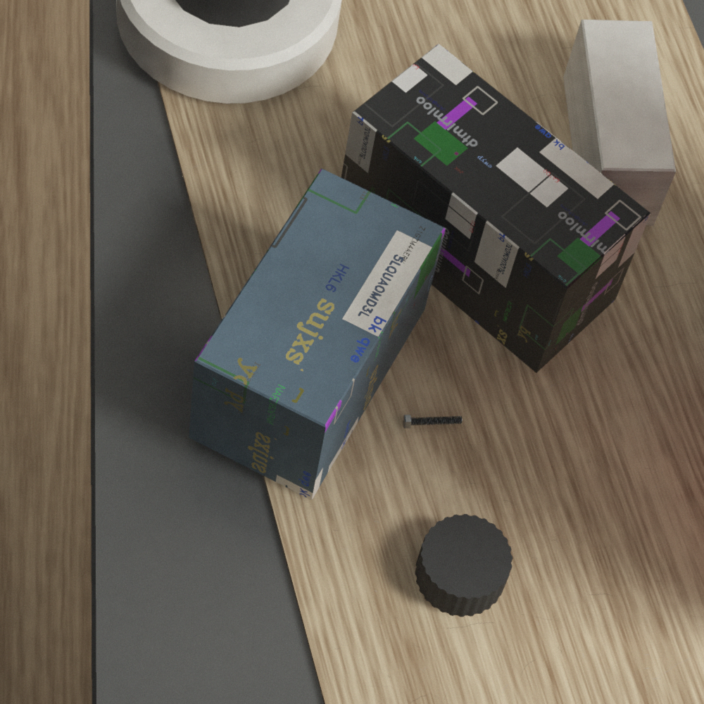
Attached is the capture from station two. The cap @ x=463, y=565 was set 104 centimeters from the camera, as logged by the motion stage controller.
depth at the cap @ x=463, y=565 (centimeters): 104
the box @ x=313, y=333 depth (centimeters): 103
